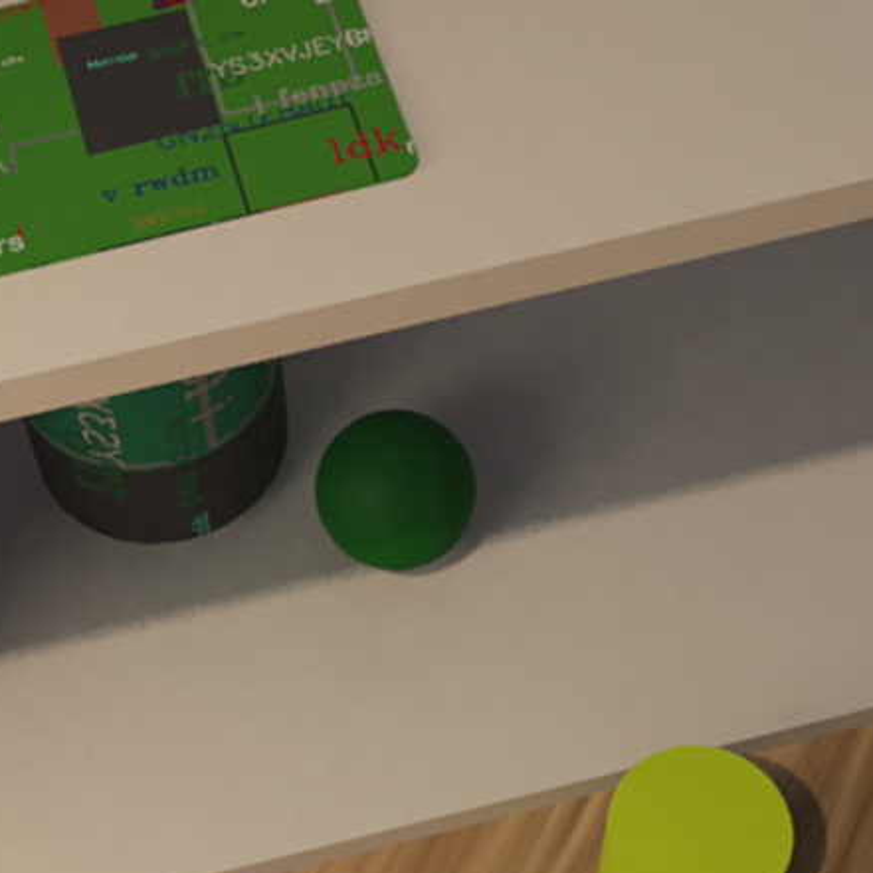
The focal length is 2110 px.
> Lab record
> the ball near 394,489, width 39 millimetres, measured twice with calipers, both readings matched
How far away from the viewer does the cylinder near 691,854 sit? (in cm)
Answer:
44.8 cm.
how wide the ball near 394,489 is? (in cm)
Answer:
3.9 cm.
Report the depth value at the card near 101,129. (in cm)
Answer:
33.7 cm.
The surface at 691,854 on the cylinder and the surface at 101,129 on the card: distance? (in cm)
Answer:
21 cm.
